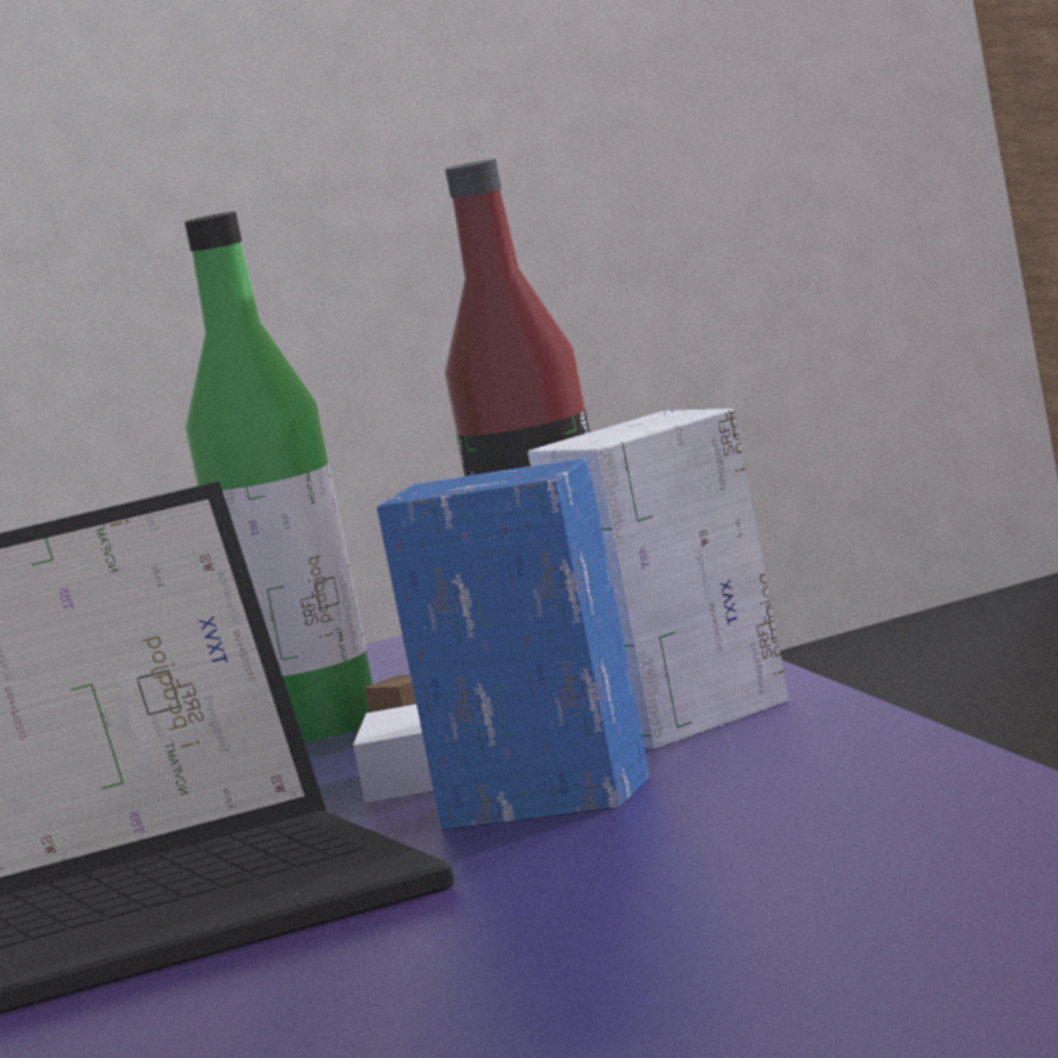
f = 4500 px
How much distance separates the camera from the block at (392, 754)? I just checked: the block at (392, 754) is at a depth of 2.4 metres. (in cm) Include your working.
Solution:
Distance from the camera ~ 240.0 cm (from the question)
Answer: 240.0 cm
